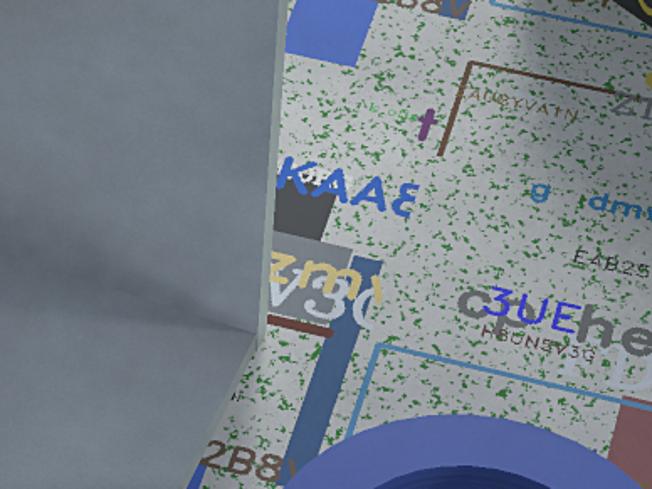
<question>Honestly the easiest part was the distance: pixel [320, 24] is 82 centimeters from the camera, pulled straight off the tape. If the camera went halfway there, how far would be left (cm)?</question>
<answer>41 centimeters</answer>
